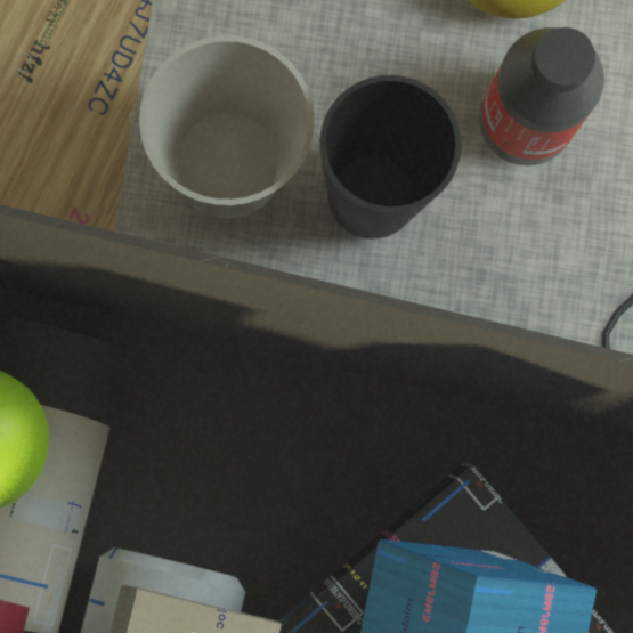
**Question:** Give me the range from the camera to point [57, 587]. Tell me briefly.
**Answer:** Around 89.8 cm.

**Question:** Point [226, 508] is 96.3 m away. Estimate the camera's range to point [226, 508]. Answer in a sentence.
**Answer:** I think there's been a mix-up: it looks like 96.3 cm, not 96.3 m.

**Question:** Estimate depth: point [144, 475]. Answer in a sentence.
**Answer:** Its depth is about 96.4 cm.

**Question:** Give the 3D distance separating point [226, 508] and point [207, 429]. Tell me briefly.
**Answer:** Just about 4.4 cm.

